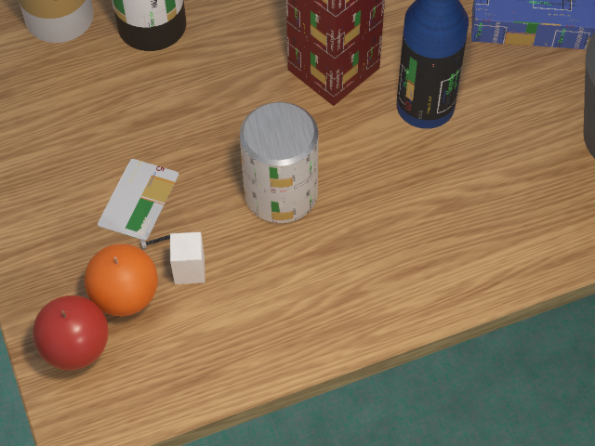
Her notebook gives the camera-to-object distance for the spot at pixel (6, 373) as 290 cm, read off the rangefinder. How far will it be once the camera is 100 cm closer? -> That comes to 190 cm.
